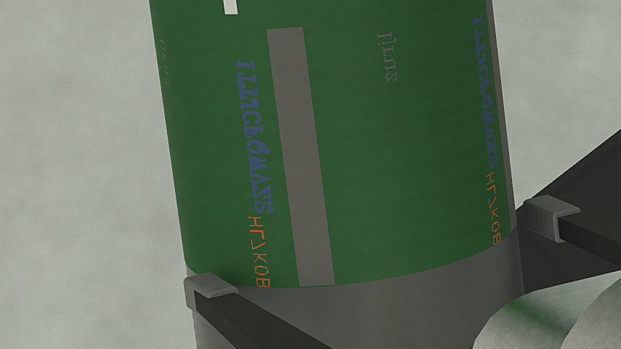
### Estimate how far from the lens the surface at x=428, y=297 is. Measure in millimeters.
roughly 819 millimeters

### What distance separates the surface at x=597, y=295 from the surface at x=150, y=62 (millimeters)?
roughly 1135 millimeters

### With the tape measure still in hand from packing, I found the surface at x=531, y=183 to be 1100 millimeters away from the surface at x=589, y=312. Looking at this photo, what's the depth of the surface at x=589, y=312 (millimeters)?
roughly 656 millimeters

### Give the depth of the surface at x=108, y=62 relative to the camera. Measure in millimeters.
roughly 1782 millimeters

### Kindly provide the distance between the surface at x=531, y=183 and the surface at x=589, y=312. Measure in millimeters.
1100 millimeters

